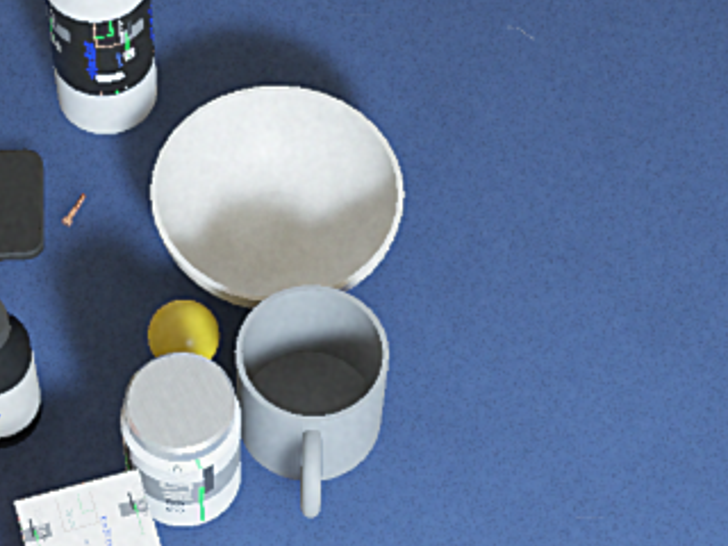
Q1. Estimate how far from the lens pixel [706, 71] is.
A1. roughly 1.339 m

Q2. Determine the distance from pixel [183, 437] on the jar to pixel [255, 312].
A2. roughly 0.093 m

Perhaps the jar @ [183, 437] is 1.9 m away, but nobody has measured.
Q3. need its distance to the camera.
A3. roughly 1.096 m

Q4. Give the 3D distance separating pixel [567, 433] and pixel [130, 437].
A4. roughly 0.254 m

